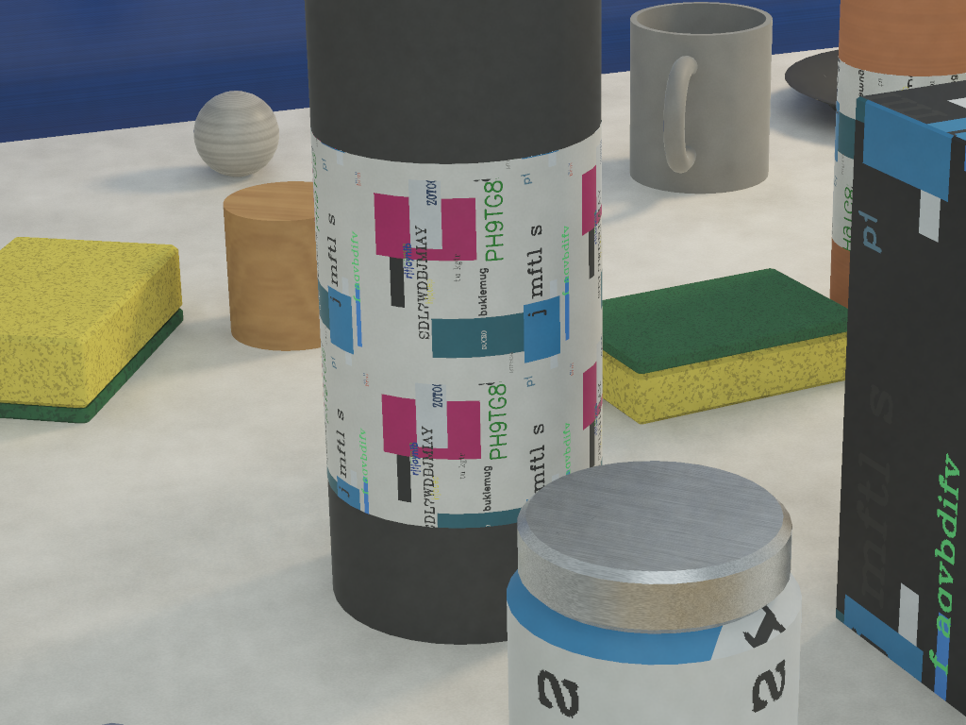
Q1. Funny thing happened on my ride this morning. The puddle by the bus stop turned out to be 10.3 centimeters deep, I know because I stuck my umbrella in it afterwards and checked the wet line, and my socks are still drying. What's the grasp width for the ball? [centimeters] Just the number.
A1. 4.2

